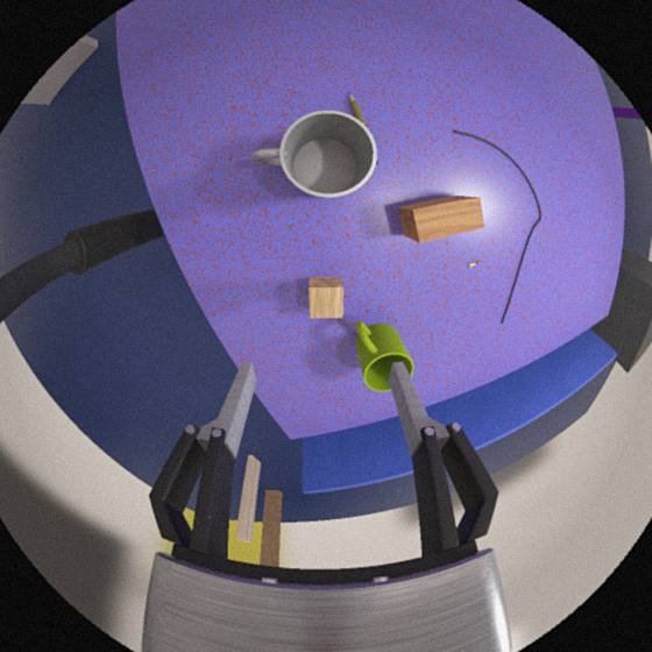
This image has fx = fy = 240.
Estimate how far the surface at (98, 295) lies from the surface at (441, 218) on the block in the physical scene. 1.739 meters.
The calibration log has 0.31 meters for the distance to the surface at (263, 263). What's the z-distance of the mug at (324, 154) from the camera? 0.235 meters.
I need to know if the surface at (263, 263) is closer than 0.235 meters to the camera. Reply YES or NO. NO.
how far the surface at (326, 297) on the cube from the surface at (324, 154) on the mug 0.185 meters.
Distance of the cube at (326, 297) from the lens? 0.294 meters.
